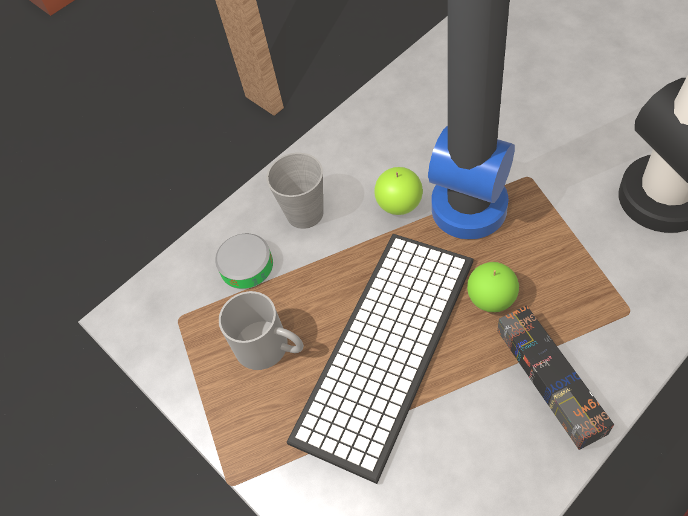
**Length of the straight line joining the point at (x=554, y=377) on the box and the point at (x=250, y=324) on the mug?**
about 43.2 centimetres

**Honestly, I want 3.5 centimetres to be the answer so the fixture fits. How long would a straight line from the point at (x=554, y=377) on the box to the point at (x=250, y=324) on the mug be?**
about 43.2 centimetres

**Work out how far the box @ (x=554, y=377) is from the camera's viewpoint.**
about 90.8 centimetres

